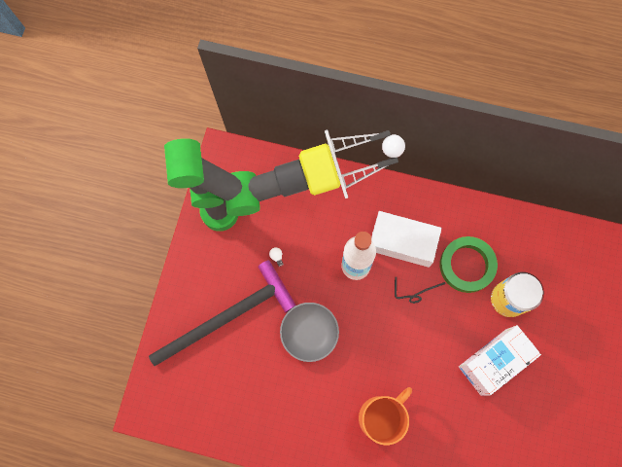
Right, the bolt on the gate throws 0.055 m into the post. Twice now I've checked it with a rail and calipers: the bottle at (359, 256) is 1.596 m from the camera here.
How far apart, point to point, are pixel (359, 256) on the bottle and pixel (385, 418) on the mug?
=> 0.456 m
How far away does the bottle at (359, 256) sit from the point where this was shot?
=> That's 1.596 m.
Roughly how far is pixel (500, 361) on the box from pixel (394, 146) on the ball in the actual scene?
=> It comes to 0.611 m.
